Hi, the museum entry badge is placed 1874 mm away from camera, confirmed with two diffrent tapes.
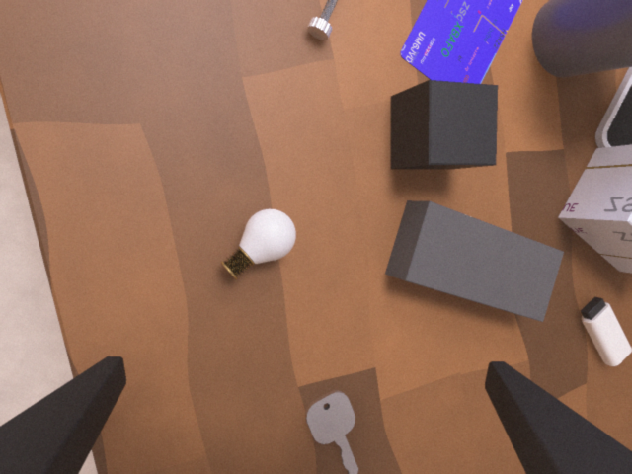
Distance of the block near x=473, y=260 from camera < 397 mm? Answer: yes
